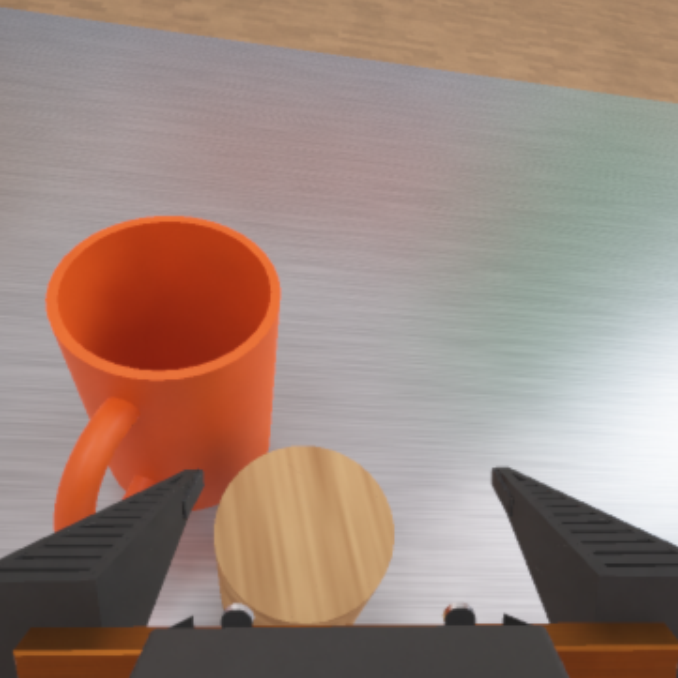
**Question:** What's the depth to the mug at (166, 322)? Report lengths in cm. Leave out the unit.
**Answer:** 22.2

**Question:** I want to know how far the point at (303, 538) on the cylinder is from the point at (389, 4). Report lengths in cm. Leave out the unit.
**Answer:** 238.6

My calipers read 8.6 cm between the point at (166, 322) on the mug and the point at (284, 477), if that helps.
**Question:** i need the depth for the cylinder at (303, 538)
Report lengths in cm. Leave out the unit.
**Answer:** 16.1

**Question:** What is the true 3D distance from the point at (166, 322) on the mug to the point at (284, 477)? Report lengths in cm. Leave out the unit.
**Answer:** 8.6

